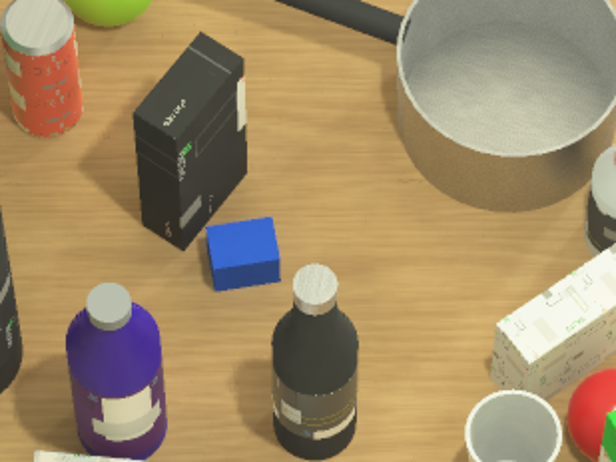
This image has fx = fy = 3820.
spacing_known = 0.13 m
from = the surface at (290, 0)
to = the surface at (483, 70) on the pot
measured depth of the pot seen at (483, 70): 2.13 m
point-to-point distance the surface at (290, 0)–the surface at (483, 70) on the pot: 0.13 m
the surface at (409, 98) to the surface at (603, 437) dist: 0.24 m
